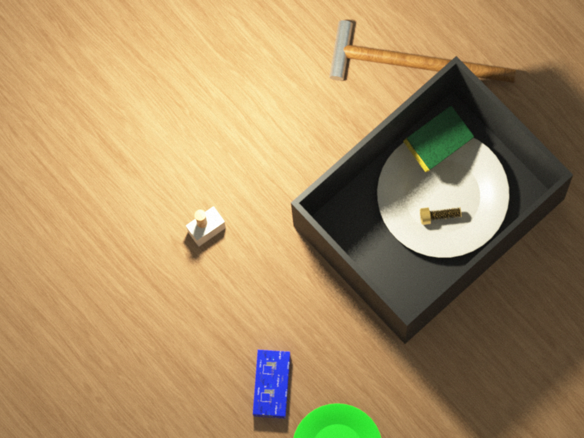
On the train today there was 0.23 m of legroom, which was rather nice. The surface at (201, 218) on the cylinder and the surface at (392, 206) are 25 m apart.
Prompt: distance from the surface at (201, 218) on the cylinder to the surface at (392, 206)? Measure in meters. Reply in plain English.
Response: Roughly 0.36 m. The 25 m figure must have the wrong number or unit.

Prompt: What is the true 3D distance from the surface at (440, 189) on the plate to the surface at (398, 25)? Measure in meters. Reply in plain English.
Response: My estimate is 0.33 m.

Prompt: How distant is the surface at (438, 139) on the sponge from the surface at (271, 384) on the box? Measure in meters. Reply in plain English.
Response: It's about 0.54 m.

